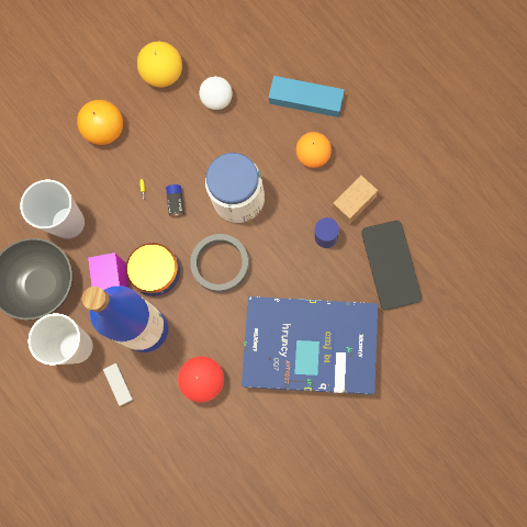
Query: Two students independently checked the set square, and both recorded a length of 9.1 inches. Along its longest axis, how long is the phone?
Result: around 5.6 inches
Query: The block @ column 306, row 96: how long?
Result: around 5 inches
